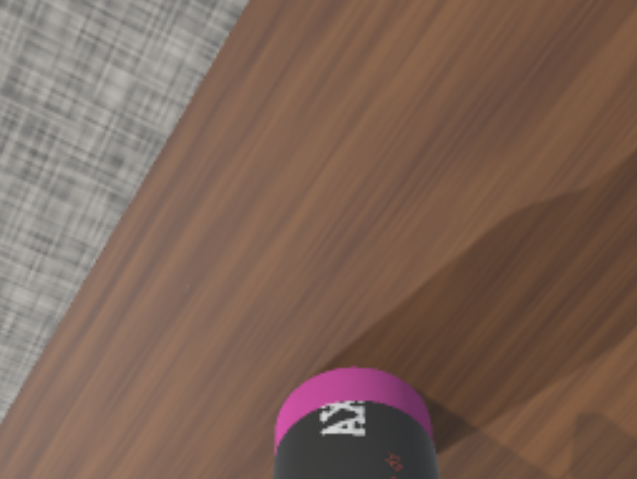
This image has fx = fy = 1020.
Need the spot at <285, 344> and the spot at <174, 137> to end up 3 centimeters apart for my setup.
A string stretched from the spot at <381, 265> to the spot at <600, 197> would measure 6 centimeters.
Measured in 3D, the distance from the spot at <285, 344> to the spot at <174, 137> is 6 centimeters.
